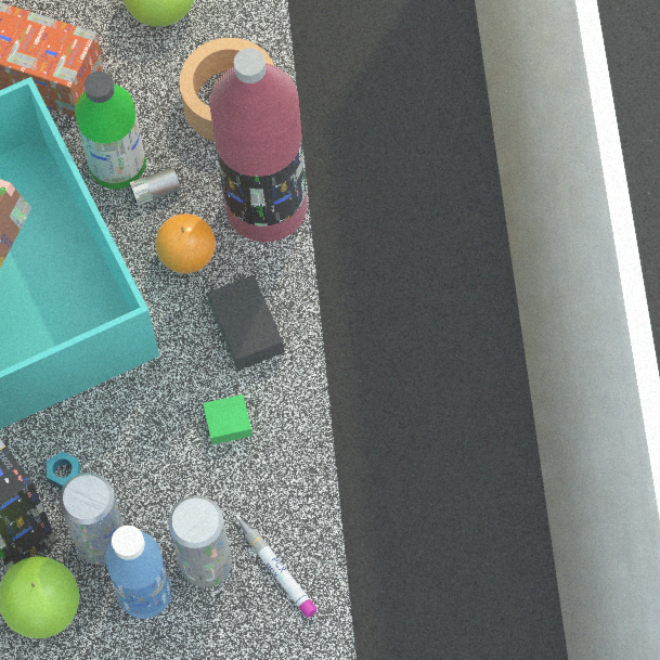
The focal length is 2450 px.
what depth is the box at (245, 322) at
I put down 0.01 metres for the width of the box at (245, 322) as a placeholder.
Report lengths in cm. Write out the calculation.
Real size: about 5.4 cm
Endpoints: (221, 333), (269, 312)
Size in pixels = sqrt((269 - 221)^2 + (333 - 312)^2) = 52 px
Depth = focal length * real size / size in pixels = 2450 * 5.4 / 52 = 254.4 cm
